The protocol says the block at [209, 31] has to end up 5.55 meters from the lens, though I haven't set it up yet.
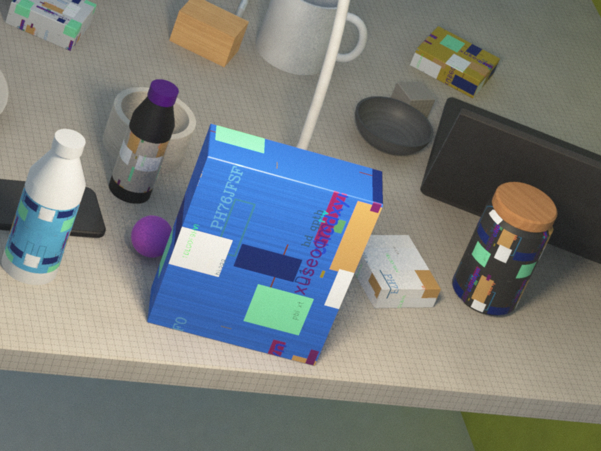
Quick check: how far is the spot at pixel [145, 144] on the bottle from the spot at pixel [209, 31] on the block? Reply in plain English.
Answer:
About 0.33 meters, straight-line.
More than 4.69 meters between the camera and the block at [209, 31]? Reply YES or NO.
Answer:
NO.
